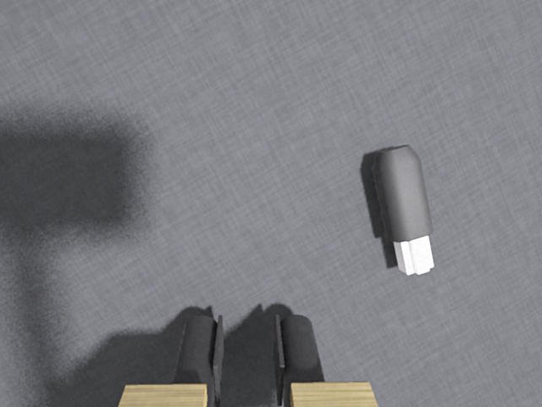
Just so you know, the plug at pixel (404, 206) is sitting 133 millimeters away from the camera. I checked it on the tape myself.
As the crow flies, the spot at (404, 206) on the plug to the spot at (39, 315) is 150 millimeters.
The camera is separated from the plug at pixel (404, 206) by 133 millimeters.
